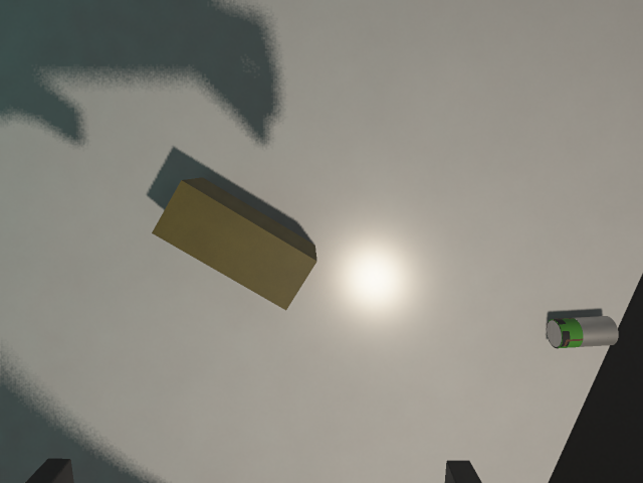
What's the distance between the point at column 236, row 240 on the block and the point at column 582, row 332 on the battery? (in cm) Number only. 30.5
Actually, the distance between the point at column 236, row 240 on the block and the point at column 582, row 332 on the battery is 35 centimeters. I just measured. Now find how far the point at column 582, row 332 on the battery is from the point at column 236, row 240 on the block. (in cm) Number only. 35
